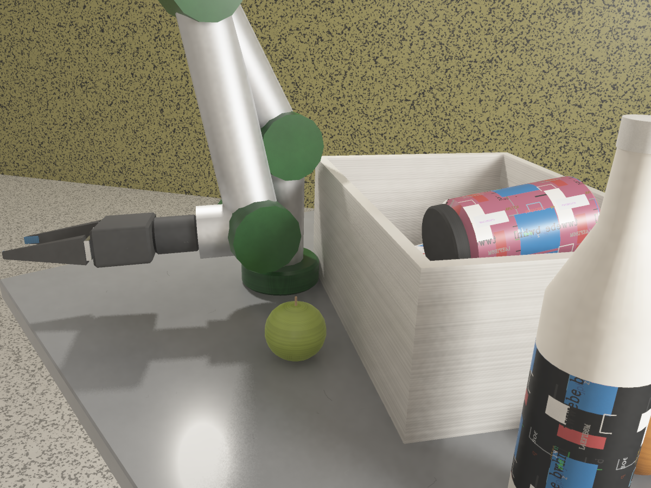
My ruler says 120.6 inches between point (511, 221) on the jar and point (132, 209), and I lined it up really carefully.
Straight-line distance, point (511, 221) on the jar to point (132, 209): 120.6 inches.
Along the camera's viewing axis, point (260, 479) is 17.9 inches out.
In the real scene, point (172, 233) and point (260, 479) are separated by 12.3 inches, point to point.
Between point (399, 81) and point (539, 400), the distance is 111.4 inches.
